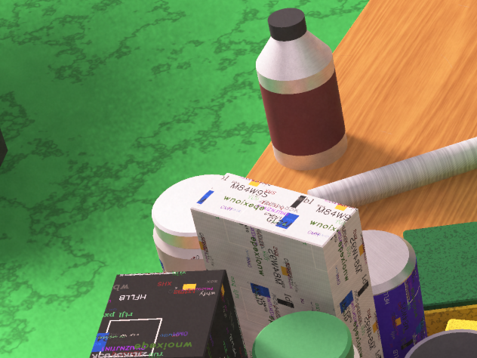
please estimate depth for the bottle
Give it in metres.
1.21 m

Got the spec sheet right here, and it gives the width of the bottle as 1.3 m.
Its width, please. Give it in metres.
I think there's been a mix-up: it looks like 0.06 m, not 1.3 m.

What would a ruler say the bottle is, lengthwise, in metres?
0.14 m

